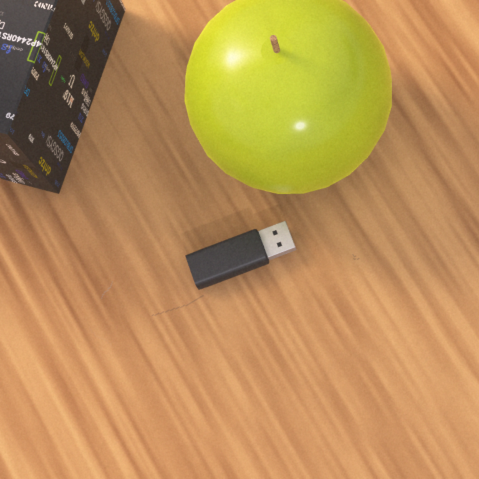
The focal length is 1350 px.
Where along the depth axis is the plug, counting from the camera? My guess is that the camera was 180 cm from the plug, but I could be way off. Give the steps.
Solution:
True span ≈ 1.5 cm
Opposite edges: (234, 236), (247, 271)
Apparent span = sqrt((247 - 234)^2 + (271 - 236)^2) = 37 px
Depth = focal length * true span / apparent span = 1350 * 1.5 / 37 = 54.7 cm
